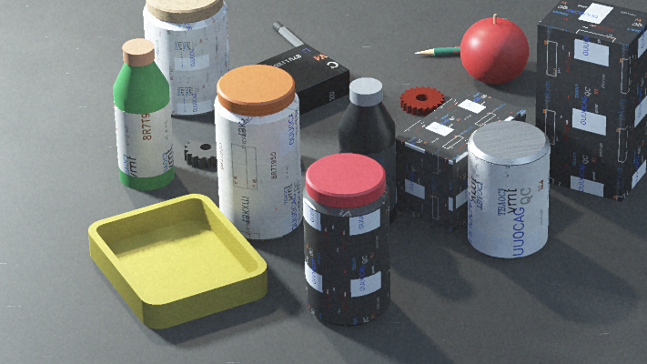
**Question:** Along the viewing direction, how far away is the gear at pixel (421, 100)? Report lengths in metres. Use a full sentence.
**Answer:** The gear at pixel (421, 100) sits 2.73 metres from the camera.

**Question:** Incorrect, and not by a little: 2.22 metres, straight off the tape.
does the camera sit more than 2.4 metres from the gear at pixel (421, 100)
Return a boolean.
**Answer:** false

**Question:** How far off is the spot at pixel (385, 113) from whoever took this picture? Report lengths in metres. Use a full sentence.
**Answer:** The camera sees the spot at pixel (385, 113) at a depth of 2.03 metres.

